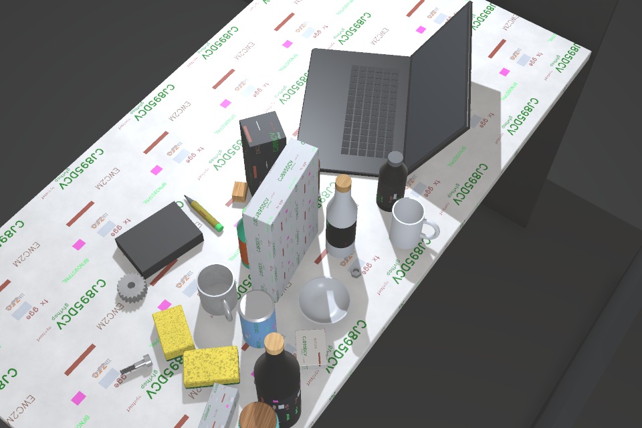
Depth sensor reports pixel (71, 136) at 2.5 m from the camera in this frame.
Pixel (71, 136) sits 2.5 m from the camera.
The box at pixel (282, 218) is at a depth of 1.3 m.
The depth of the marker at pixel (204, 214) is 1.5 m.
